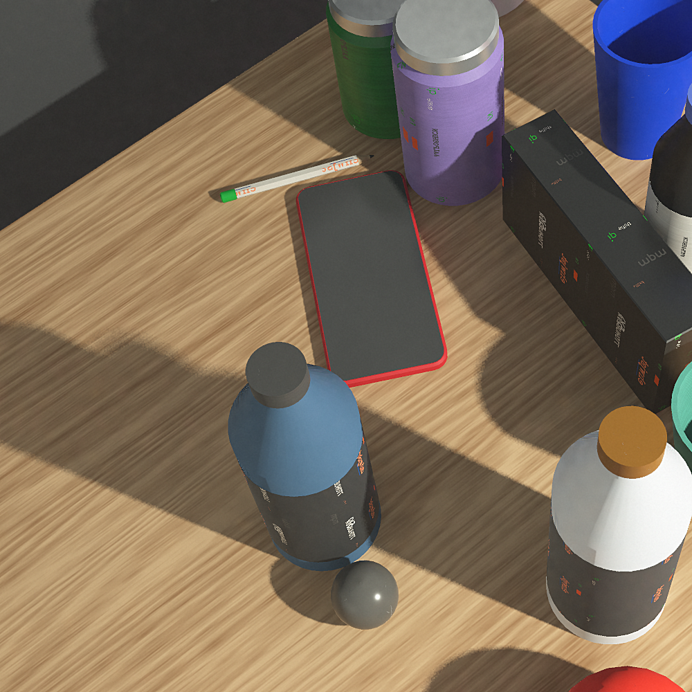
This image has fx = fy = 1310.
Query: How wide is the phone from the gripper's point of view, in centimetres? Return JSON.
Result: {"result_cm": 7.7}
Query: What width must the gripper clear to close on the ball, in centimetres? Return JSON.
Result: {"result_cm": 3.8}
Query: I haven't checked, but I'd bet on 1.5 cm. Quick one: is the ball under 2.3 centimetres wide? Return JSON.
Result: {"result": false}
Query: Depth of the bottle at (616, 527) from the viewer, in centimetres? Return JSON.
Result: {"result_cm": 61.1}
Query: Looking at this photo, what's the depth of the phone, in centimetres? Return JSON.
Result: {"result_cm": 86.7}
